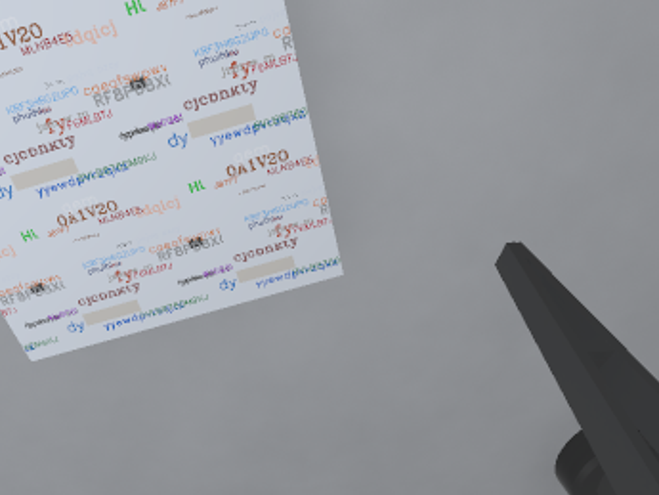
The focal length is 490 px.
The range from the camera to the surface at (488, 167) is 10.7 inches.
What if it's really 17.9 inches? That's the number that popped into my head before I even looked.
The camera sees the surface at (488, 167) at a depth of 10.7 inches.
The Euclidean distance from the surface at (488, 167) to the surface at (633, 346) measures 7 inches.
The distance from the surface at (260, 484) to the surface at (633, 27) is 13.5 inches.
